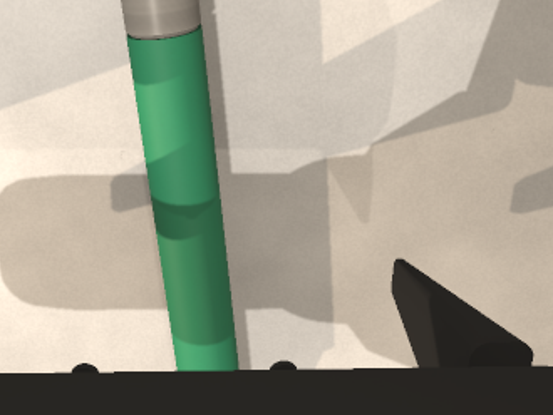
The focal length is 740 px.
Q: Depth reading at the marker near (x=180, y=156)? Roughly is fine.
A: About 17 centimeters
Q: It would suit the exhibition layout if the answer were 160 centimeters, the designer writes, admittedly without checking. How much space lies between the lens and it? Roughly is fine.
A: About 17 centimeters
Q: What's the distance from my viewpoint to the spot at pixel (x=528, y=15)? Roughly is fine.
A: About 18 centimeters
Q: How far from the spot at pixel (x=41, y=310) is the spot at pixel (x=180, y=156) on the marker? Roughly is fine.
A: About 7 centimeters
